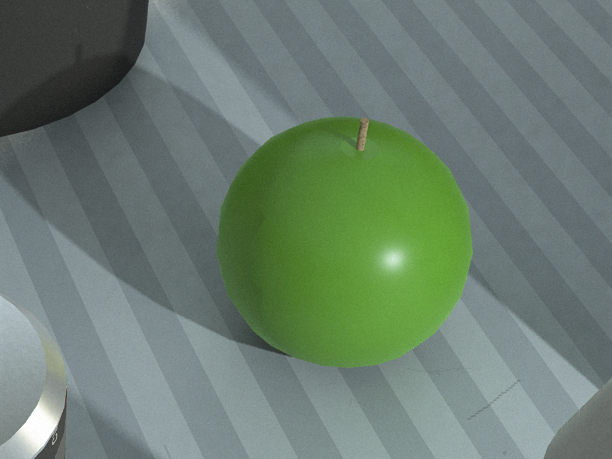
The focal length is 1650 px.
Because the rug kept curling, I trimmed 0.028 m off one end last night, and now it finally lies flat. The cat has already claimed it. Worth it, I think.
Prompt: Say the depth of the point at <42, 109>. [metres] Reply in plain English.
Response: It's roughly 0.584 m from the lens.

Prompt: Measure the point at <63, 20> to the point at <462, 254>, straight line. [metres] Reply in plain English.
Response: Somewhere around 0.171 m.

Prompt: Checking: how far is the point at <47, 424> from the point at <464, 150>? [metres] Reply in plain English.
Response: That's roughly 0.314 m.

